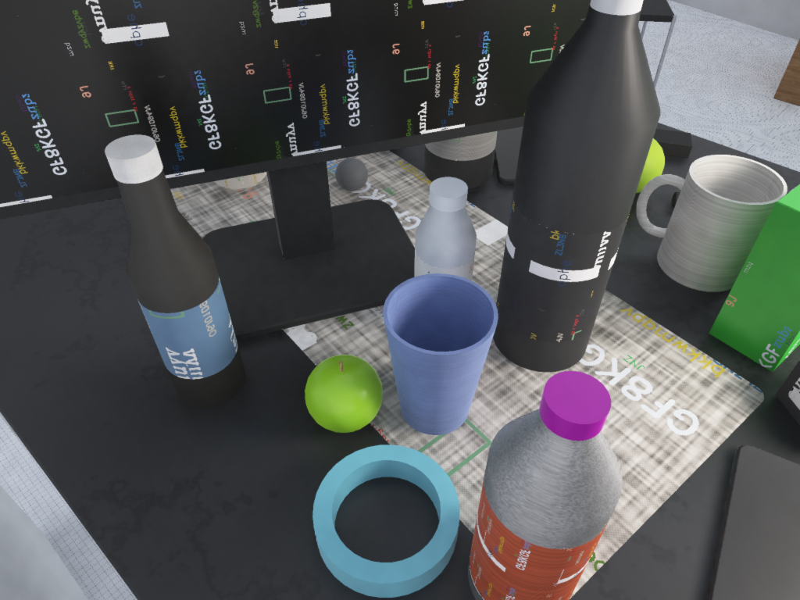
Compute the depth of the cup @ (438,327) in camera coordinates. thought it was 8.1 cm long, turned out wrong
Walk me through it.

Physical size ≈ 12.5 cm
Opposite edges: (406, 420), (453, 275)
Size in the image = √((453 − 406)² + (420 − 275)²) = 152 px
Focal length ≈ 610 px
Depth = focal length × physical size / size in the image = 610 × 12.5 / 152 = 50.2 cm
